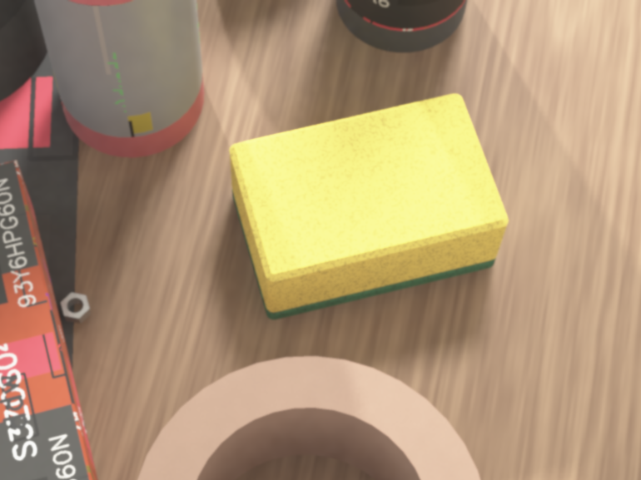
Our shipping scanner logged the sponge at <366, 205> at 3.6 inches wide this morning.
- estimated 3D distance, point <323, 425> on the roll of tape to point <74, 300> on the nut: 4.4 inches
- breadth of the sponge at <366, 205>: 3.6 inches
